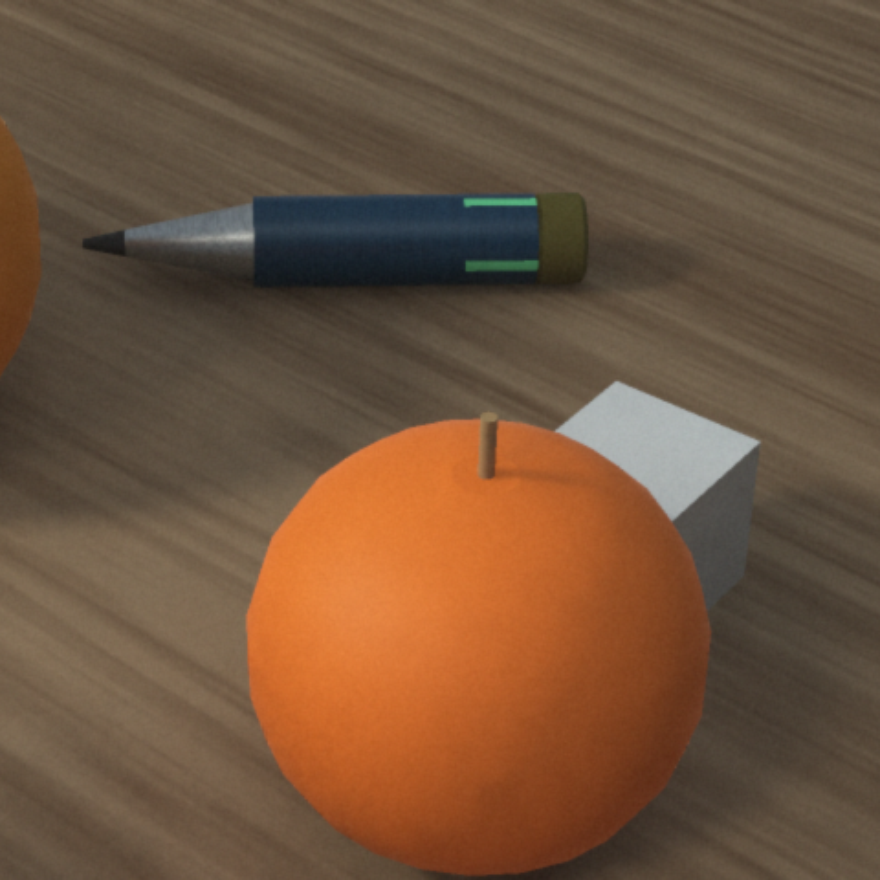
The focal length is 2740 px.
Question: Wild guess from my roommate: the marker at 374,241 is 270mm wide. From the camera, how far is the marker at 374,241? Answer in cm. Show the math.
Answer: True size ~ 1.8 cm
Opposite edges: (335, 195), (336, 284)
Apparent size = sqrt((336 - 335)**2 + (284 - 195)**2) = 89 px
Depth = focal length * true size / apparent size = 2740 * 1.8 / 89 = 55.4 cm
